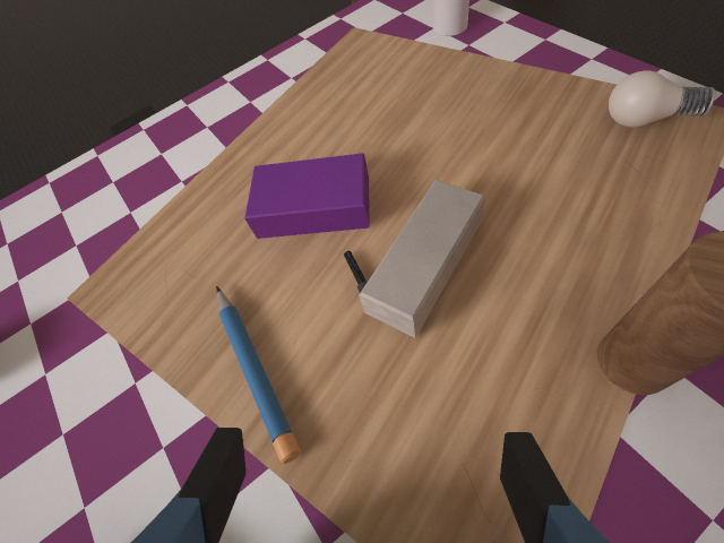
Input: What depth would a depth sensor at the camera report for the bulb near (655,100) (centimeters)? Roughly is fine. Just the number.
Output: 24
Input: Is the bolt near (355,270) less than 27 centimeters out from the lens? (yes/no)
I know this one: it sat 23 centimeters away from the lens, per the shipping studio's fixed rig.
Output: yes
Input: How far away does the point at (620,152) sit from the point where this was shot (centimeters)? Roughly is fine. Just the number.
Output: 25
